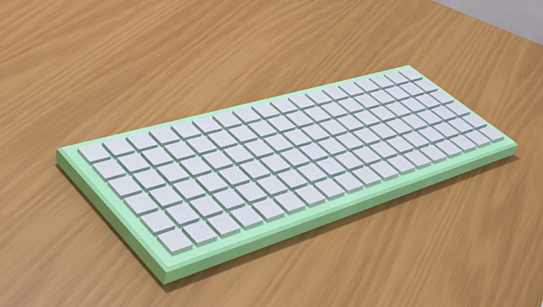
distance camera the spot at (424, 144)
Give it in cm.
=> around 72.2 cm
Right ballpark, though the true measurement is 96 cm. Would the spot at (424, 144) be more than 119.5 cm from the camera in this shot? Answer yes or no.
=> no
